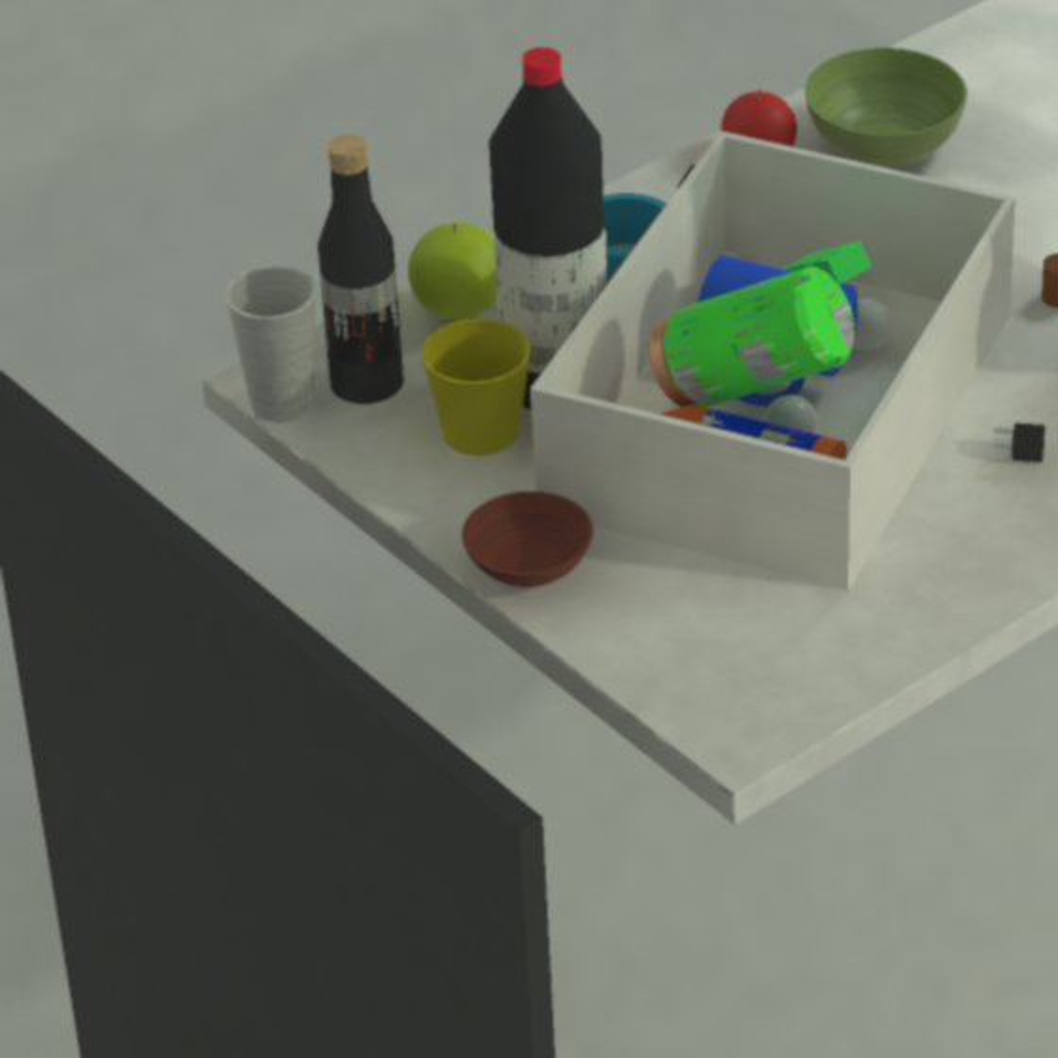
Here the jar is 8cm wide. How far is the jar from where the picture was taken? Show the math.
Actual size ≈ 8.0 cm (your figure)
Edge pixels: (736, 292), (767, 387)
Size in pixels = √((767 - 736)² + (387 - 292)²) = 100 px
Focal length ≈ 3800 px
Distance from the camera = focal length × actual size / size in pixels = 3800 × 8.0 / 100 = 304.0 cm
